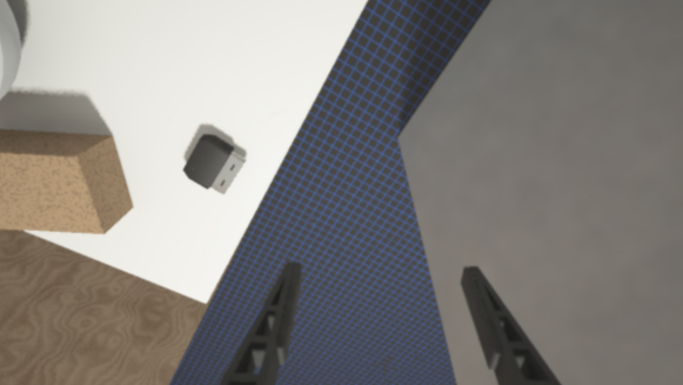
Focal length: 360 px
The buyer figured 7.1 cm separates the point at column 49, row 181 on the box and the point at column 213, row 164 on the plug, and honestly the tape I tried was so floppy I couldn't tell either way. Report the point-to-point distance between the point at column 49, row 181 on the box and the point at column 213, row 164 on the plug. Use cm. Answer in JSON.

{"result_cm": 9.7}

